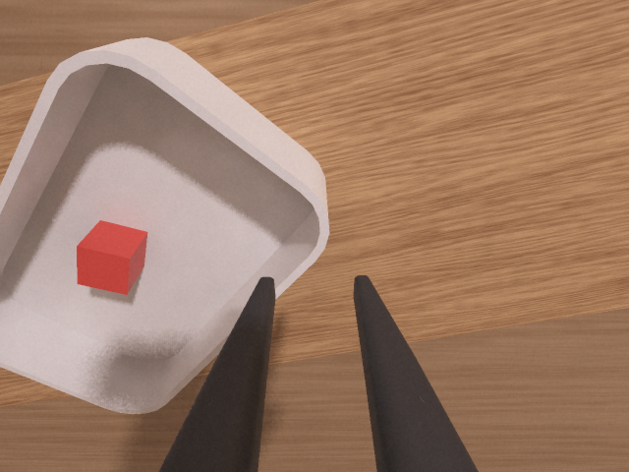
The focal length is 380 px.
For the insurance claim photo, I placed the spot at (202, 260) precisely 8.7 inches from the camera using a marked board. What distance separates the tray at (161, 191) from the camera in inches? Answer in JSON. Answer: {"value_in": 7.8}
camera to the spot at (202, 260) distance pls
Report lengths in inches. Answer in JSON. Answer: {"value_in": 8.7}
